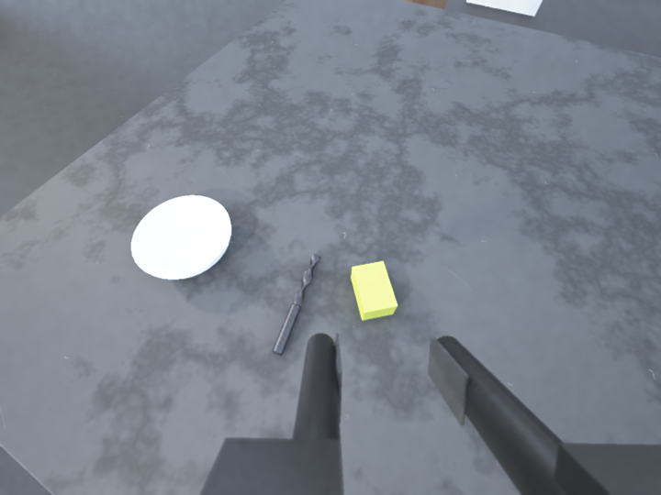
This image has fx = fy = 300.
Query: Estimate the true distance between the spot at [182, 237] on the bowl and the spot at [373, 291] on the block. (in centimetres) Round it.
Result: 18
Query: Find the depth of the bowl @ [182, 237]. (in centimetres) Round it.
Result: 28
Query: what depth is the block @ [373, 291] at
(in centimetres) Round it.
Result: 23
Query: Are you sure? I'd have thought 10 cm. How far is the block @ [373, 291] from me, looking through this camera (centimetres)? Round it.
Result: 23
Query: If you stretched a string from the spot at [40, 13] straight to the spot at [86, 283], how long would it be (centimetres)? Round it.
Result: 259
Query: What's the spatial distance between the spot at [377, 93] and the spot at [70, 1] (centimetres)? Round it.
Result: 261
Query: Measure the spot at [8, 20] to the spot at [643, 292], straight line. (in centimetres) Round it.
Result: 296
